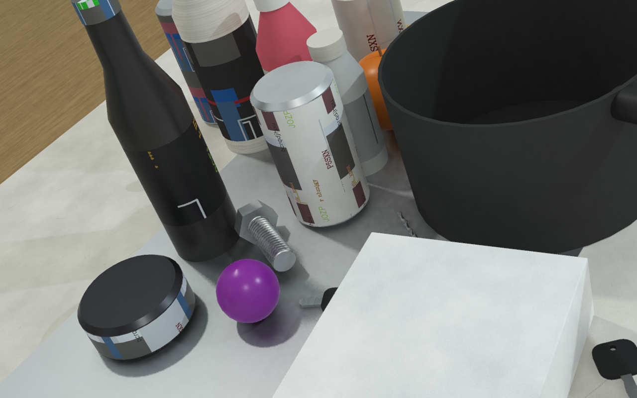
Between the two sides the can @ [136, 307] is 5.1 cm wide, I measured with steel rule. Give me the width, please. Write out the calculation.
True size = 5.1 cm (from the question)
No estimate is needed, so the answer is 5.1 cm.
